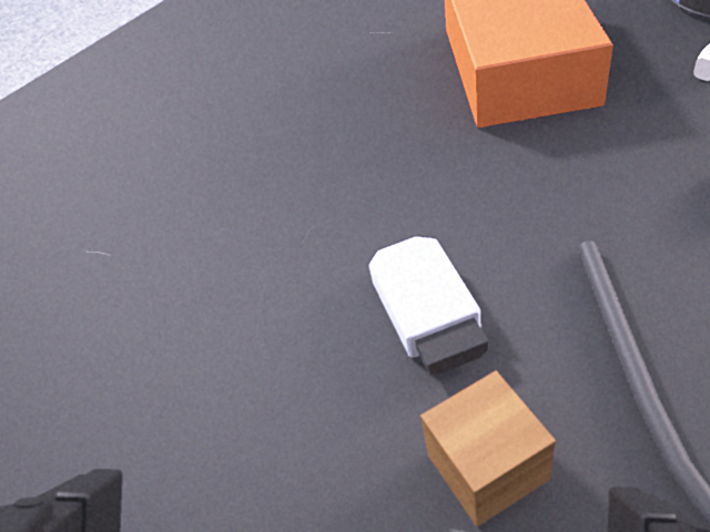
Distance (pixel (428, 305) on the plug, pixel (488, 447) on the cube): 6 cm
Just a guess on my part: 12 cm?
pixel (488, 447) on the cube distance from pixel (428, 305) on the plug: 6 cm
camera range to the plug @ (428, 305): 21 cm
